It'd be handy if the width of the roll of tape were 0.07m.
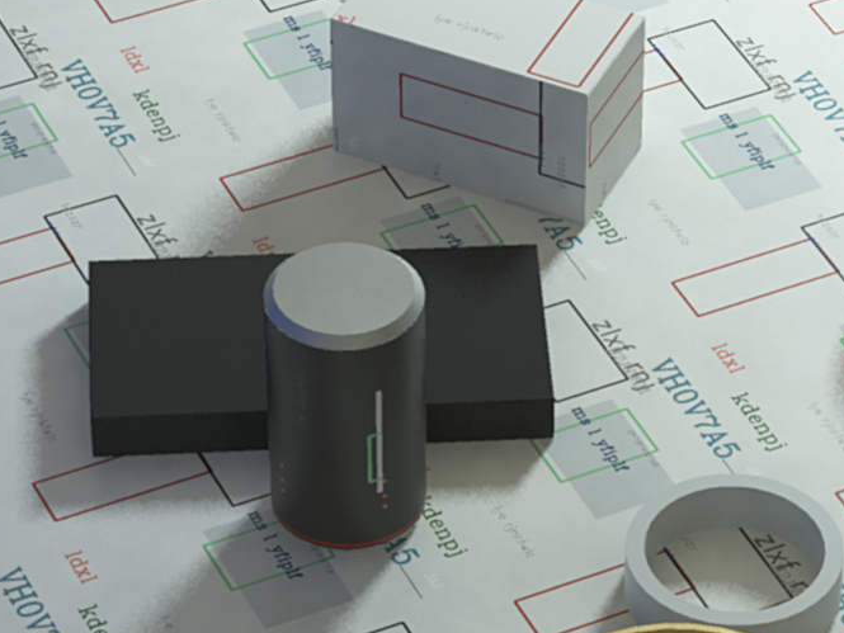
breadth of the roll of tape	0.09m.
